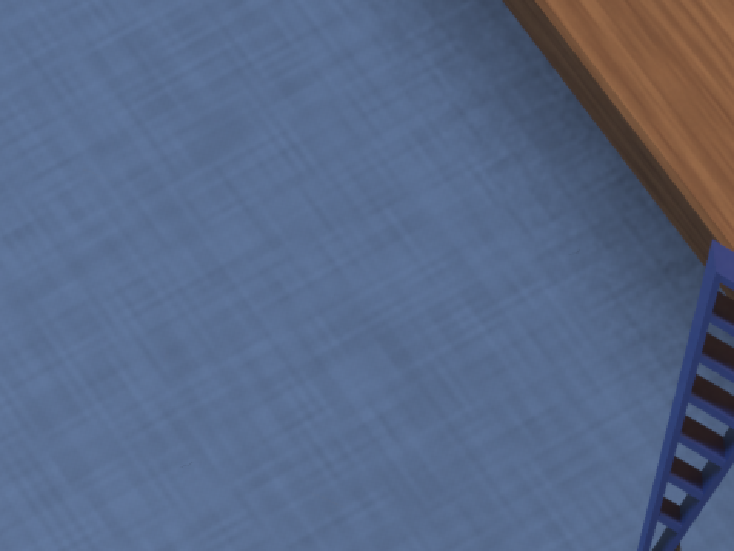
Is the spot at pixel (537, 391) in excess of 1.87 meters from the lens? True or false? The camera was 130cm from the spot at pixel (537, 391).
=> False.
